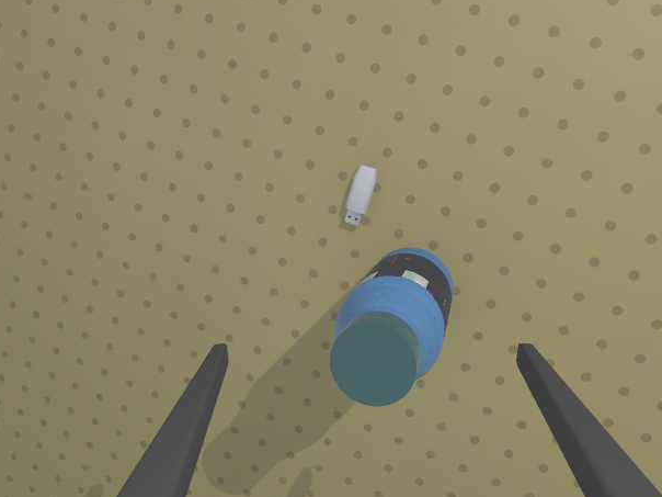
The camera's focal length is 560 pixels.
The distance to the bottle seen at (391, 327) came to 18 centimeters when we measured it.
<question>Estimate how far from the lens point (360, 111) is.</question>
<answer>~26.4 centimeters</answer>
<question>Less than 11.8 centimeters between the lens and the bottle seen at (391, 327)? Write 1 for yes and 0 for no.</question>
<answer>0</answer>
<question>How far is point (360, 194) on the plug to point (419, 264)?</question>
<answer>~4.8 centimeters</answer>
